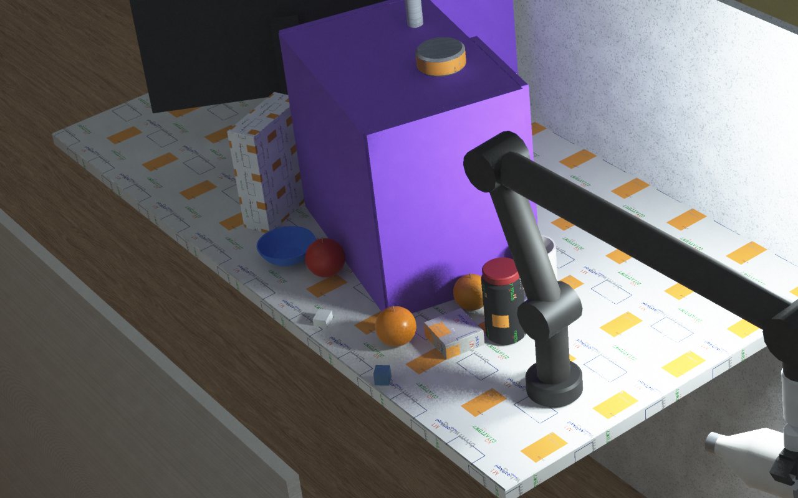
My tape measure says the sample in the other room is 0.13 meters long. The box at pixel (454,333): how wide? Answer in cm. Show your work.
Distance ≈ 296.5 cm
Edge pixels: (431, 342), (476, 324)
Size in pixels = sqrt((476 - 431)^2 + (342 - 324)^2) = 48 px
Focal length ≈ 1750 px
Actual size = distance * size in pixels / focal length = 296.5 * 48 / 1750 = 8.1 cm
